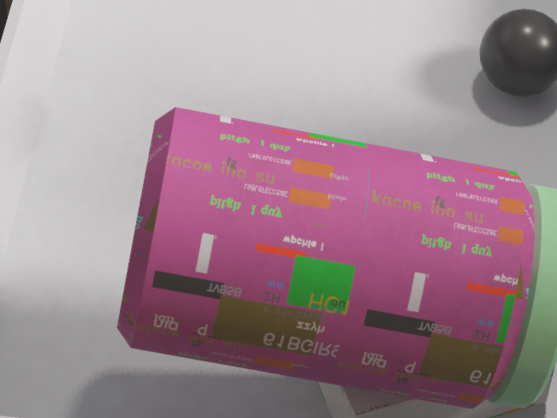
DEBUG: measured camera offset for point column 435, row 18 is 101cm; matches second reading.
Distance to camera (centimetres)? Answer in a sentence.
The distance from the camera to point column 435, row 18 is 101cm.
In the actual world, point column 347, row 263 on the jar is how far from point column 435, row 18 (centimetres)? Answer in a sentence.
The 3D distance between point column 347, row 263 on the jar and point column 435, row 18 comes to 31.6cm.
